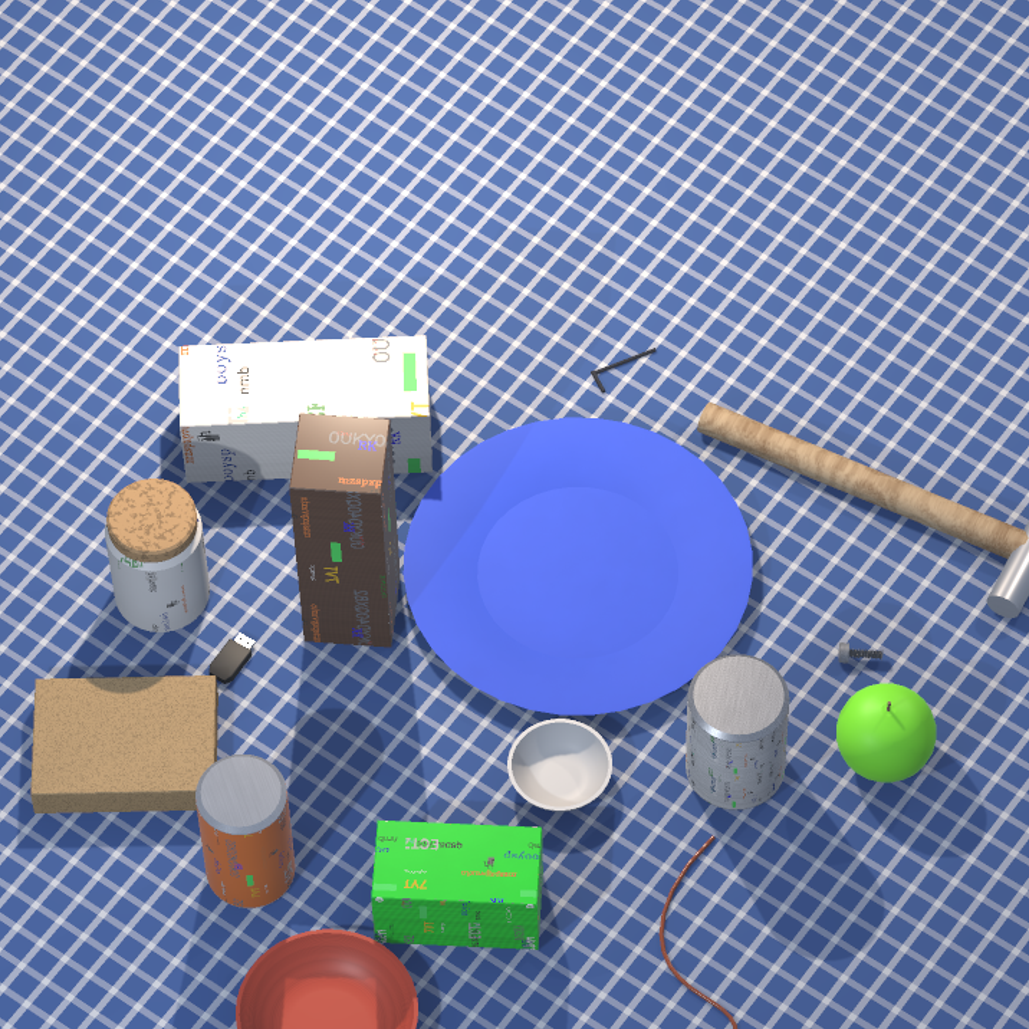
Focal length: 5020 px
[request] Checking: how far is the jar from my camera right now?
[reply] 3.73 m
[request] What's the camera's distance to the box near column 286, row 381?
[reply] 3.84 m
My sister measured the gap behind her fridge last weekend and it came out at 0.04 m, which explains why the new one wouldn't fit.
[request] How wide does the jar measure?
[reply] 0.07 m
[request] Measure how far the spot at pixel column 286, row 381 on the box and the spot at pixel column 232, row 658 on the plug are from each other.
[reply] 0.22 m
